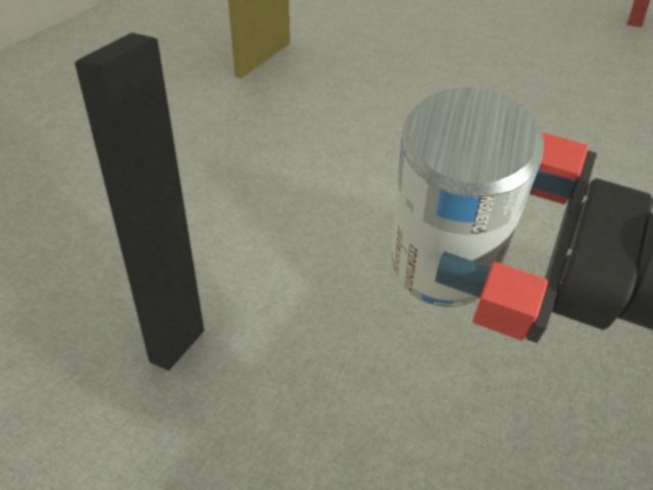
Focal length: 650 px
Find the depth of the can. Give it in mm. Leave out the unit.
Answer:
289
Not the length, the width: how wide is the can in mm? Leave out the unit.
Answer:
64
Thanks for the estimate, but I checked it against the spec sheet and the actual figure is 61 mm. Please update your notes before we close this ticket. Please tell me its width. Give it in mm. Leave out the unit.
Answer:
61
